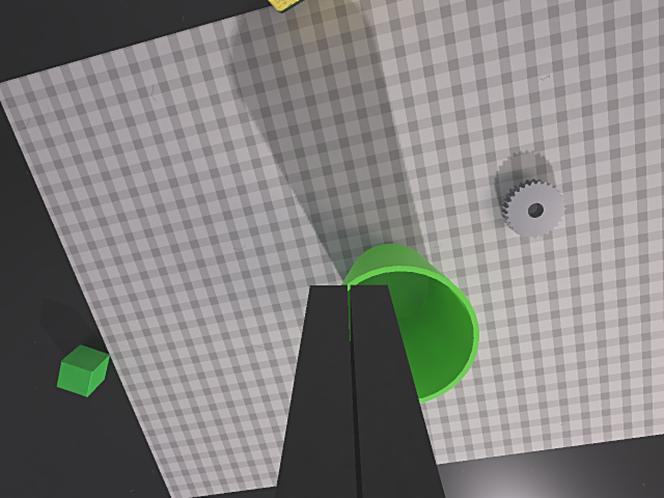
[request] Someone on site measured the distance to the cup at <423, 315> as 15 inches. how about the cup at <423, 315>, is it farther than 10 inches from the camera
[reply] Yes
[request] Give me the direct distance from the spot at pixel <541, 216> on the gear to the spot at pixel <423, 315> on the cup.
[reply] Around 4.9 inches
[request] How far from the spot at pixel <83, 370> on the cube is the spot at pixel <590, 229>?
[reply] Around 18.4 inches
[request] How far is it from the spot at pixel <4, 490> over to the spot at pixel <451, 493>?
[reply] Around 19.7 inches
